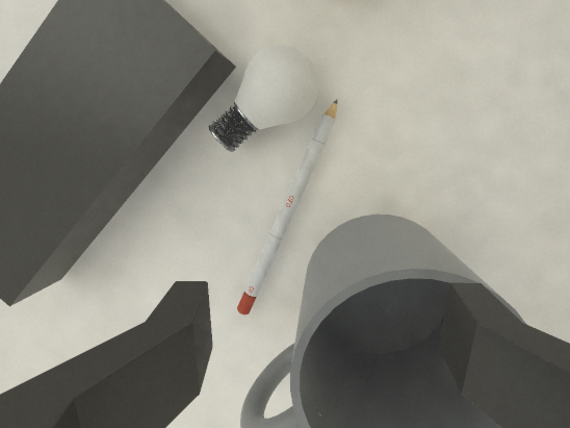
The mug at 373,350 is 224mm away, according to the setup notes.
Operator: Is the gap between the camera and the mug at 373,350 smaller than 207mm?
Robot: no
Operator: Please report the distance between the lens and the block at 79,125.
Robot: 181mm.
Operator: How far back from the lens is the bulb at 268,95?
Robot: 172mm from the camera.
